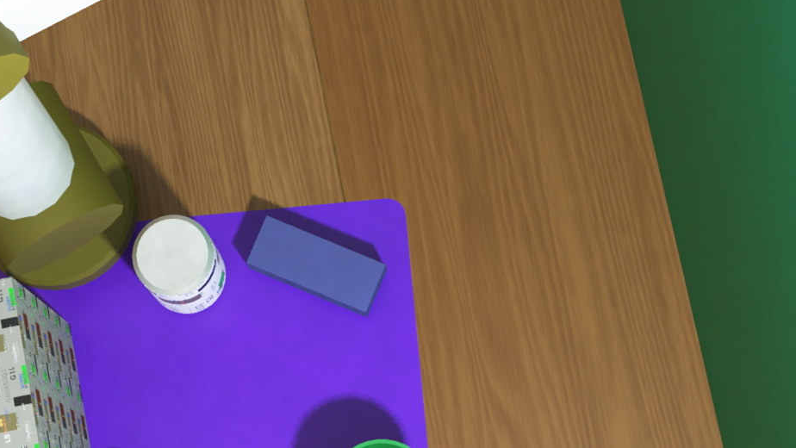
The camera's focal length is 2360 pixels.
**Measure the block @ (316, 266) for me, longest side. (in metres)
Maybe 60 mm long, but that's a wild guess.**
roughly 0.11 m

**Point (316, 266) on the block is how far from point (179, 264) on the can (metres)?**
roughly 0.14 m

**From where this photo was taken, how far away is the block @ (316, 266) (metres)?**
roughly 1.98 m

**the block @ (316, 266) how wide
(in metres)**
roughly 0.05 m

